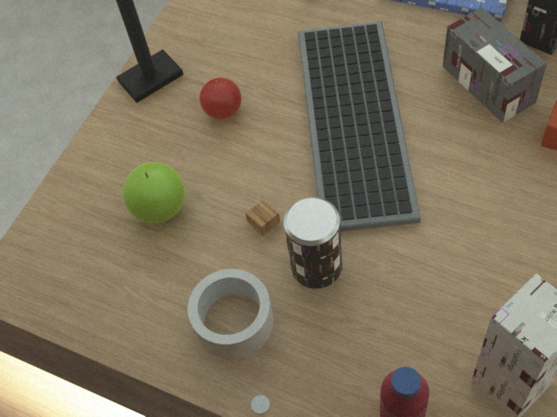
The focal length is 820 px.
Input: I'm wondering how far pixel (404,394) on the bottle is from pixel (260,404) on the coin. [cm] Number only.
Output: 19.9
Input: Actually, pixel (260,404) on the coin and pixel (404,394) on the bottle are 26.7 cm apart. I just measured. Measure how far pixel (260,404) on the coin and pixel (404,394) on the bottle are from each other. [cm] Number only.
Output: 26.7
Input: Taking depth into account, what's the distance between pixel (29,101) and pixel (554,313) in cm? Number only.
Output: 248.4
